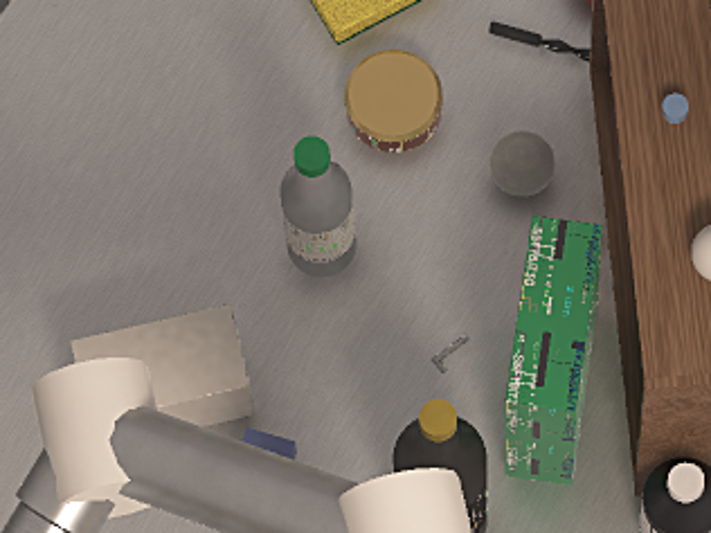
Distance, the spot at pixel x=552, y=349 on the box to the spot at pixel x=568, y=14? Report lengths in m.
0.44 m
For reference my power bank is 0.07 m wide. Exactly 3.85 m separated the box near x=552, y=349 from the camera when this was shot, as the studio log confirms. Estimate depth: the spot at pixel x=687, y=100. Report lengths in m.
3.82 m
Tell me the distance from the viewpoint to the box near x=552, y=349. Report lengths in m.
3.85 m
